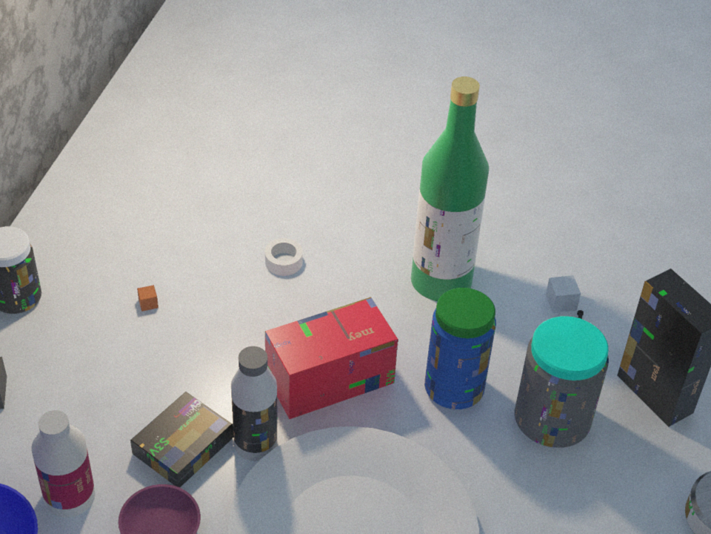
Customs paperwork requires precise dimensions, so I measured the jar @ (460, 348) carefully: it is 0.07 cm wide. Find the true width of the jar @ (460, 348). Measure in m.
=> 0.07 cm can't be right. It looks like about 0.07 m.
